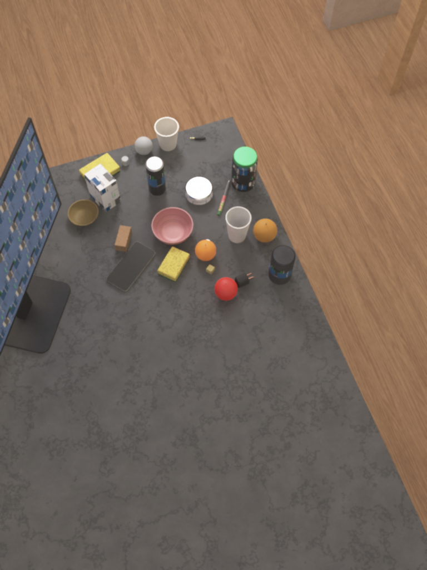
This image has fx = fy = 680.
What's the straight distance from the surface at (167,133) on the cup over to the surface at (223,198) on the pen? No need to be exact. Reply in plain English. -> Straight-line distance, the surface at (167,133) on the cup to the surface at (223,198) on the pen: 0.3 m.
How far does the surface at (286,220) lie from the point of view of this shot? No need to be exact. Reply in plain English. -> Seen from the camera, the surface at (286,220) lies at a depth of 2.8 m.
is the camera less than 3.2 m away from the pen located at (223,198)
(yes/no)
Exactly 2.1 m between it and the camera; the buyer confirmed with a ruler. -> yes
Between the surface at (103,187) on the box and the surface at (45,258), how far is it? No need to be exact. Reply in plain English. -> The straight-line distance between the surface at (103,187) on the box and the surface at (45,258) is 0.3 m.
